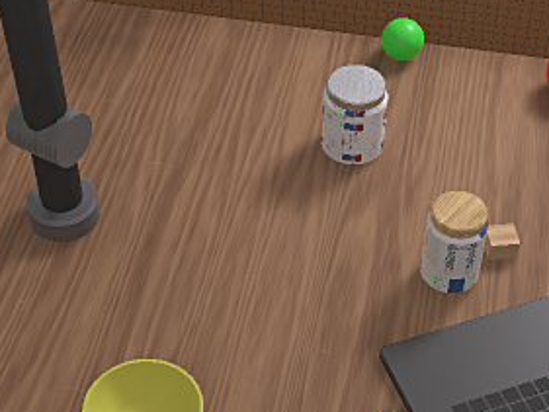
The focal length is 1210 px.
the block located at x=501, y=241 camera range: 1.4 m.
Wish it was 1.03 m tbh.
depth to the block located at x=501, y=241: 1.4 m.
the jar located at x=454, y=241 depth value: 1.31 m.
